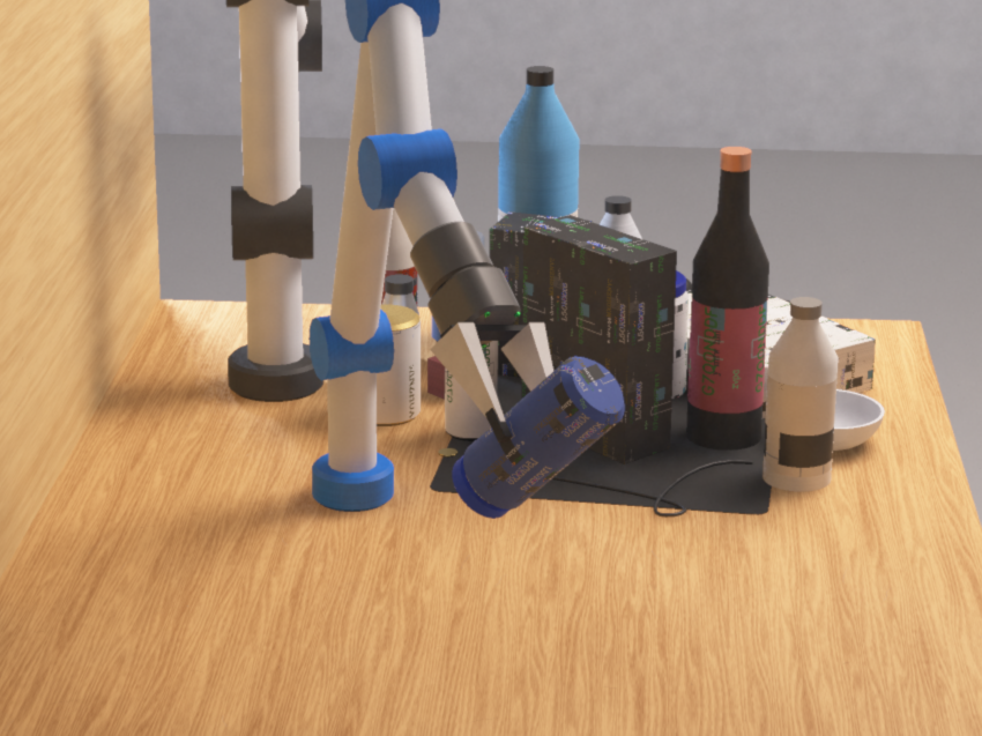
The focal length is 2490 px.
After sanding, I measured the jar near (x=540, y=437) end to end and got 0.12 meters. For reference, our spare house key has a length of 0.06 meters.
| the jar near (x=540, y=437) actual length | 0.12 meters |
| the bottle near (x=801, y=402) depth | 1.83 meters |
